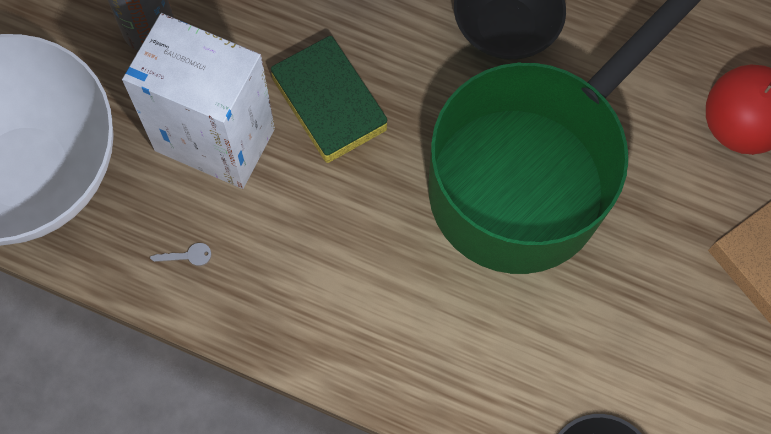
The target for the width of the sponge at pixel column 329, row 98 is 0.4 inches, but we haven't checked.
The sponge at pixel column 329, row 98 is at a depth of 41.8 inches.
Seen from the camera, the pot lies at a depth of 42 inches.
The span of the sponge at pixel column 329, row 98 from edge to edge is 2.8 inches.
